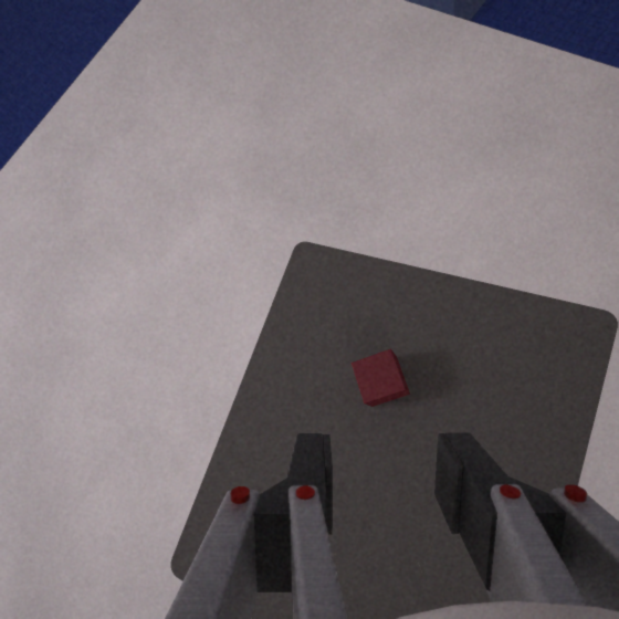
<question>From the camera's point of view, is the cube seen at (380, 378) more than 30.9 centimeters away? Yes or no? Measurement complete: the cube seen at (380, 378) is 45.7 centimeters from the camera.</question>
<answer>yes</answer>
